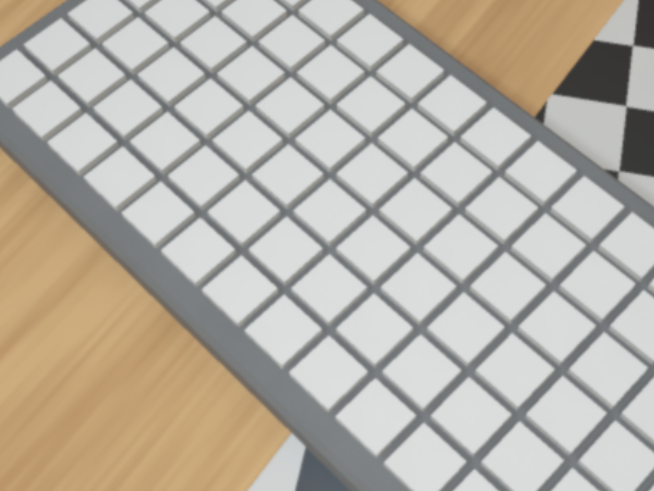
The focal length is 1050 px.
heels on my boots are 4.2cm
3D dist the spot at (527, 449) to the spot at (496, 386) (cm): 2
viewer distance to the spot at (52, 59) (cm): 35.9
